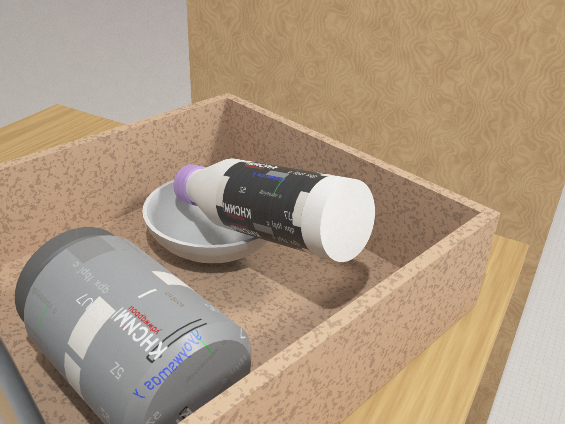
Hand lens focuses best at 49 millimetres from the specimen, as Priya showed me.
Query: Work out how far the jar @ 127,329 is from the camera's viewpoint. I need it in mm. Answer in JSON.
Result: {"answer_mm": 277}
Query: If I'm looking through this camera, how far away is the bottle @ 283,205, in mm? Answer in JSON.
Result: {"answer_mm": 358}
